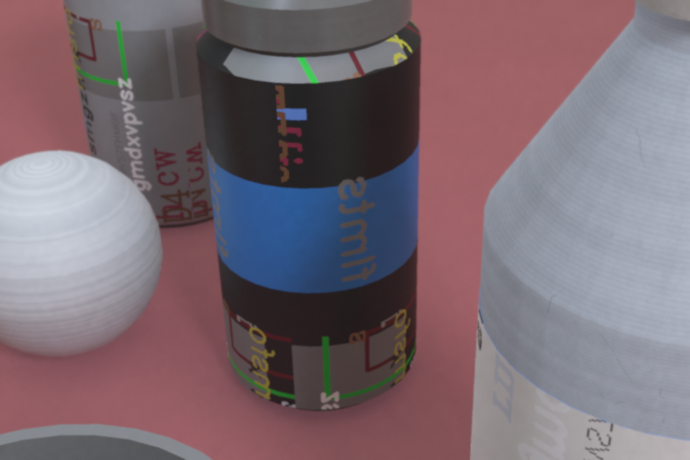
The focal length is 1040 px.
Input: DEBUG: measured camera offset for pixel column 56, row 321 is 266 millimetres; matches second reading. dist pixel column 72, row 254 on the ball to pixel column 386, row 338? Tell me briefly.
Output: 81 millimetres
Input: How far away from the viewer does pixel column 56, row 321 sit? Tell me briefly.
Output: The depth is 266 millimetres.
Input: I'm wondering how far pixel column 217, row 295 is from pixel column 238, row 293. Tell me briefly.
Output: It comes to 63 millimetres.
